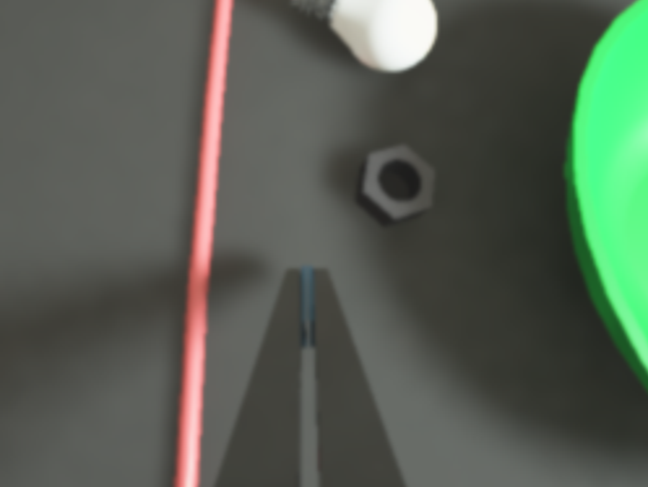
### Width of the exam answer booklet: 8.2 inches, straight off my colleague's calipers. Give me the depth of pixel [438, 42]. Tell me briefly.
About 6.8 inches.

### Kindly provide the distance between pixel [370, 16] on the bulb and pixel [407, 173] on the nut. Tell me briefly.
It's about 1.8 inches.

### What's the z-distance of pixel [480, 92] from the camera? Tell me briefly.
Approximately 6.8 inches.

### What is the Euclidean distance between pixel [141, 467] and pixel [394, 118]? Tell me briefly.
The distance is about 4.5 inches.

